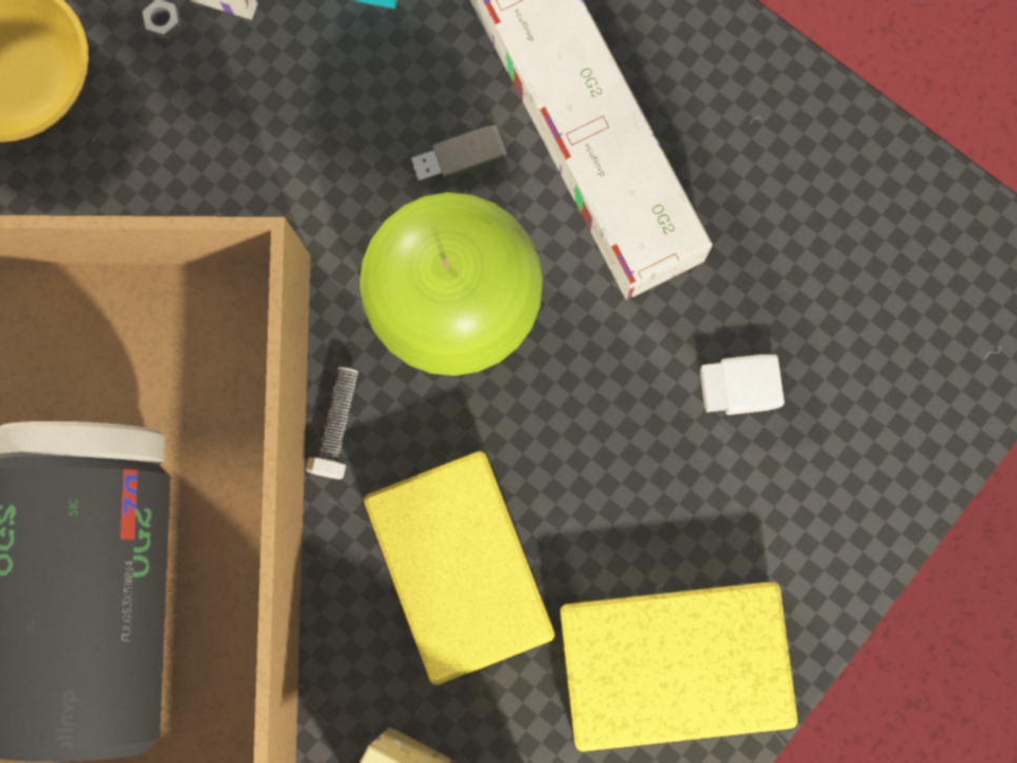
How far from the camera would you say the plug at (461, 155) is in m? 0.734
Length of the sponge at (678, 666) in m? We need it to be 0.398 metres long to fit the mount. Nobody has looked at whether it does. 0.1
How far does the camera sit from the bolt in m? 0.711
